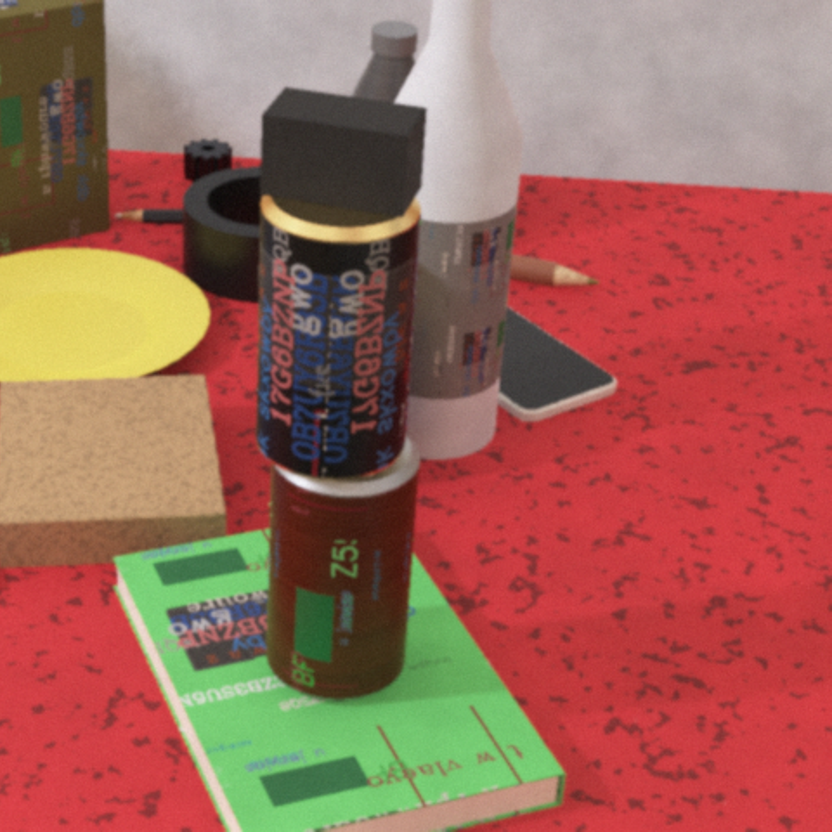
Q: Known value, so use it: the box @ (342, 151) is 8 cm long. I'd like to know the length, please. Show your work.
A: Real size ≈ 8.0 cm, as given
There's nothing to calculate: the length is 8.0 cm.
